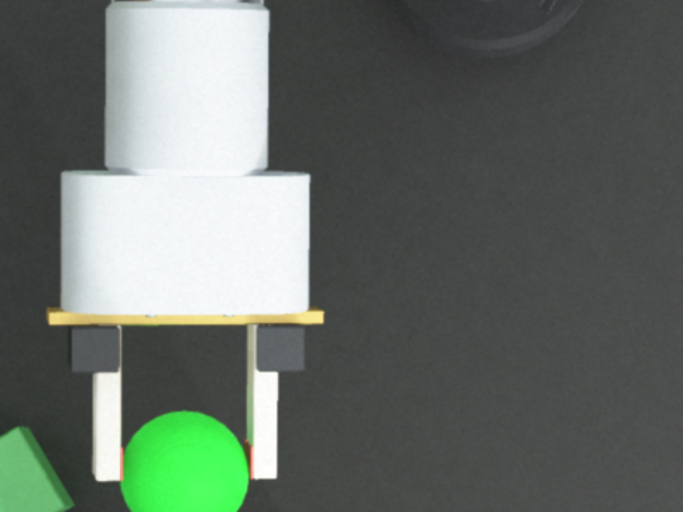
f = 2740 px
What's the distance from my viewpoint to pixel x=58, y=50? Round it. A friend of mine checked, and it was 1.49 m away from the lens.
It's 1.49 m.
